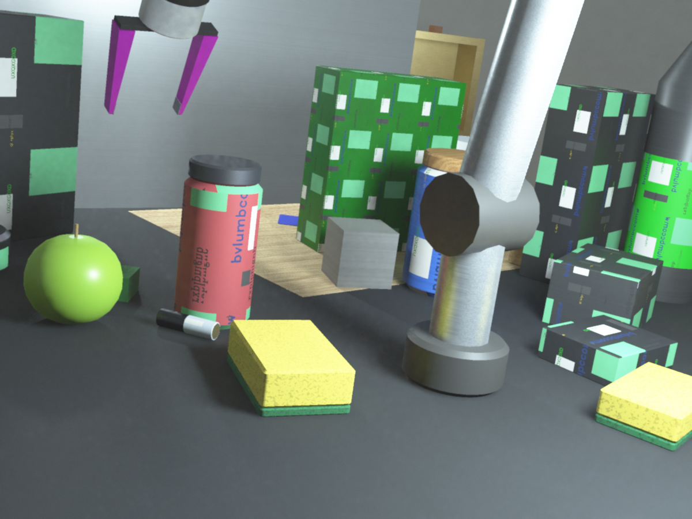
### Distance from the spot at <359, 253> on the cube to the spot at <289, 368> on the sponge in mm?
314

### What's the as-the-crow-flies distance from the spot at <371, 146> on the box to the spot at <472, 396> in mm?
414

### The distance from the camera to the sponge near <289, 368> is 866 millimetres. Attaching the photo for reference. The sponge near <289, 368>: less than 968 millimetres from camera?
yep

